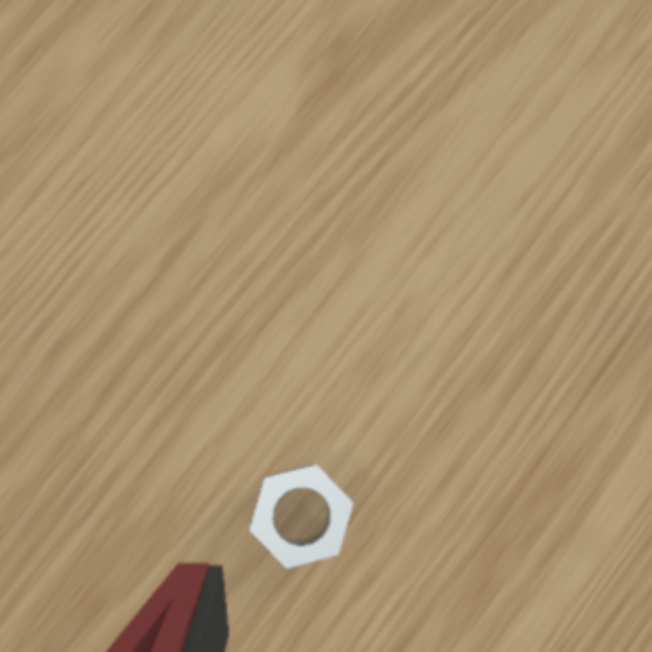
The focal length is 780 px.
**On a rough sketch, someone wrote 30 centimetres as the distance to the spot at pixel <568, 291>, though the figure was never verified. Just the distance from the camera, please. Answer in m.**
Roughly 0.306 m from the viewpoint.

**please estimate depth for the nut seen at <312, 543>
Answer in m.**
The depth is 0.27 m.

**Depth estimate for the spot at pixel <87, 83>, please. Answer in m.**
It's 0.3 m away.

